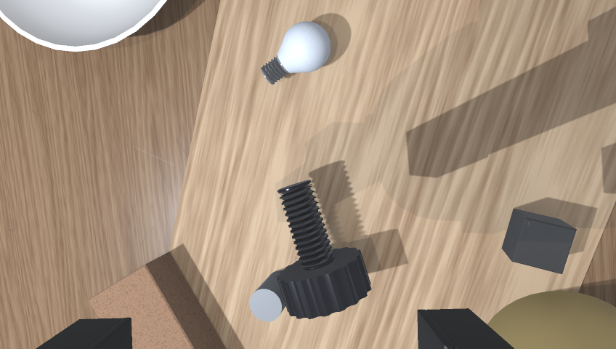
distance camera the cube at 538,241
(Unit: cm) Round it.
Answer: 19cm
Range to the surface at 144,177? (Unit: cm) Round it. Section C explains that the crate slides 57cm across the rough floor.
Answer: 27cm
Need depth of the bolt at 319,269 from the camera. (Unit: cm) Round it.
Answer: 21cm
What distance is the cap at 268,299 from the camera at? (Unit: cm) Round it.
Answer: 22cm
